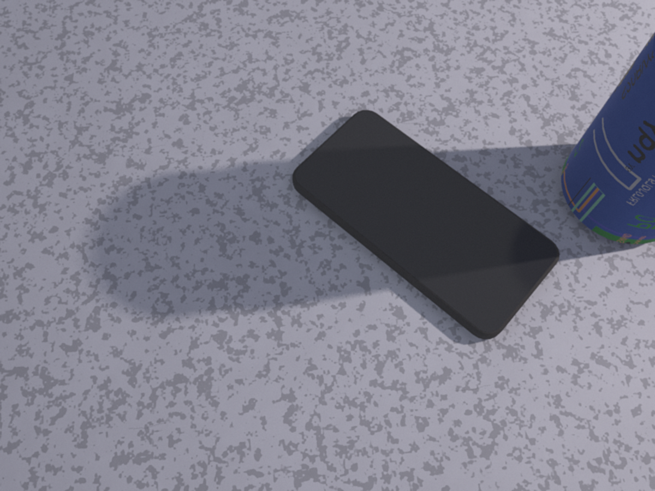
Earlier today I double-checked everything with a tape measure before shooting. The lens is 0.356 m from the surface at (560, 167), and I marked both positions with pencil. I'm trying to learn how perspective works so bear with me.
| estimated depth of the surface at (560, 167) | 0.356 m |
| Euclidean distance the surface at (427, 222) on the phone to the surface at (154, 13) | 0.238 m |
